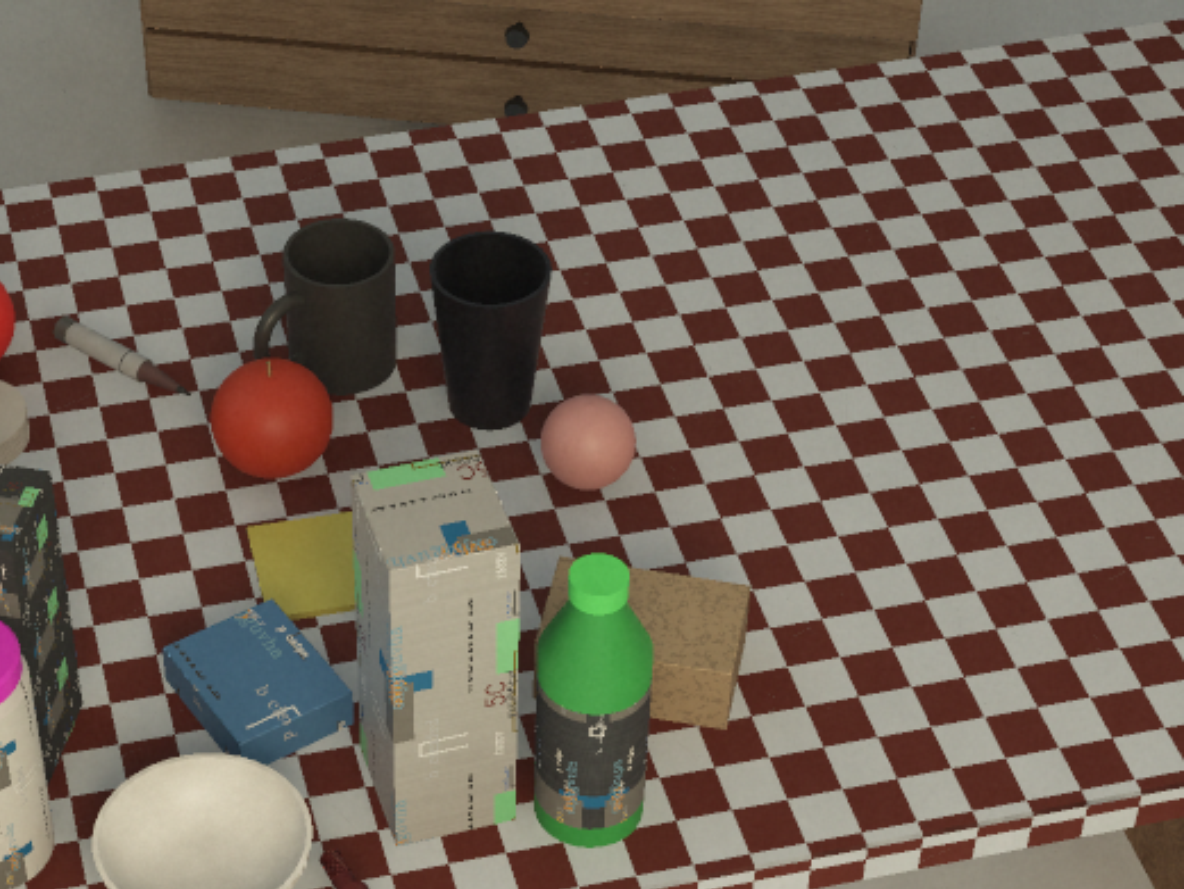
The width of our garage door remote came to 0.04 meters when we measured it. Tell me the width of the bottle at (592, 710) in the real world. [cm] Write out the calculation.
Depth: about 144.2 cm
Opposite edges: (537, 697), (648, 703)
Apparent size = sqrt((648 - 537)^2 + (703 - 697)^2) = 111 px
Focal length: about 2840 px
True size = depth * apparent size / focal length = 144.2 * 111 / 2840 = 5.6 cm
